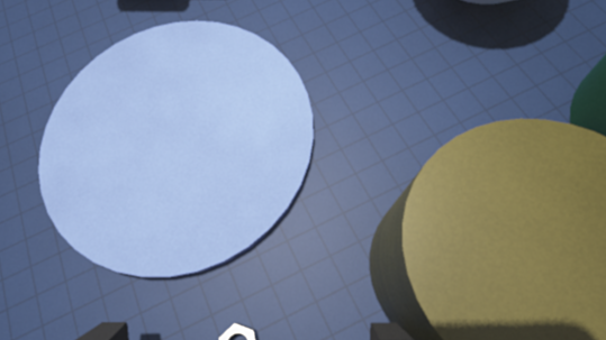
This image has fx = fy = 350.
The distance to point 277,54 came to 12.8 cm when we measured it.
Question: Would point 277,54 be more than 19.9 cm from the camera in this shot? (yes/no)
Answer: No

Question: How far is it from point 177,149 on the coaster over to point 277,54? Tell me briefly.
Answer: Straight line: 5 cm.

